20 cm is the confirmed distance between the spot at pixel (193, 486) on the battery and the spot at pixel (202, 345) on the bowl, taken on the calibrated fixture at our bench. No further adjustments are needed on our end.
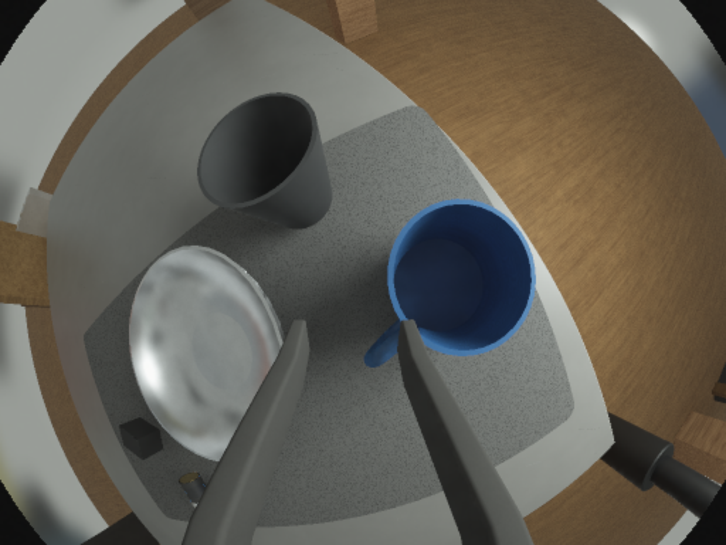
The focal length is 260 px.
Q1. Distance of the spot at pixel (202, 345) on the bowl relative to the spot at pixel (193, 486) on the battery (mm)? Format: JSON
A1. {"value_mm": 200}

